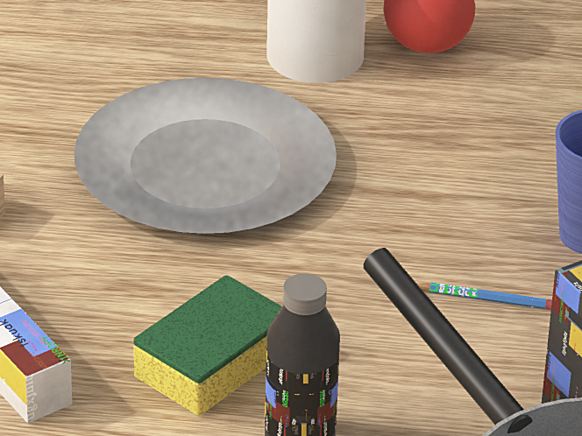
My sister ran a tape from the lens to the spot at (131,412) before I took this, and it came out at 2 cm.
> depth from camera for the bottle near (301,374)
~1.9 meters
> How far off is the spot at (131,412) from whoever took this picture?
I think there's been a mix-up: it looks like 2 meters, not 2 cm.
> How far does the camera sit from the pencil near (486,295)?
~2.1 meters
